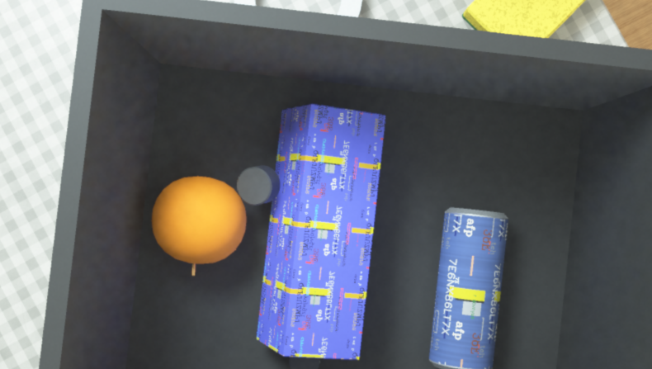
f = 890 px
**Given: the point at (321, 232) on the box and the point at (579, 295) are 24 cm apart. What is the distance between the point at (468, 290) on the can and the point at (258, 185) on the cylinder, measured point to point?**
20.6 cm.

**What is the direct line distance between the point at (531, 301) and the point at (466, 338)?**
9.5 cm.

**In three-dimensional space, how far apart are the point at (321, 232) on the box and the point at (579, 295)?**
24 cm.

